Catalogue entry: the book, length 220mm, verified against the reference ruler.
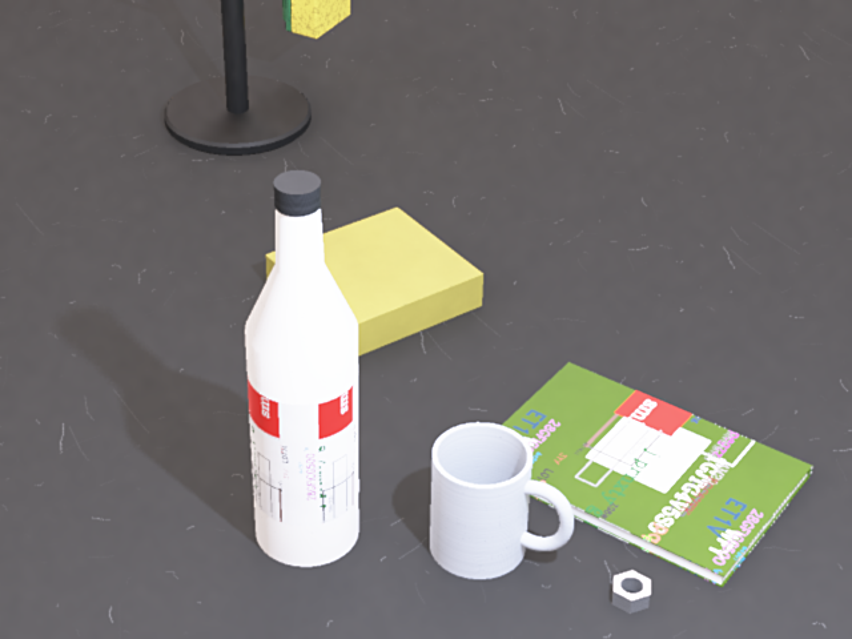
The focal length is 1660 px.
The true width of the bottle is 73mm.
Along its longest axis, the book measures 220mm.
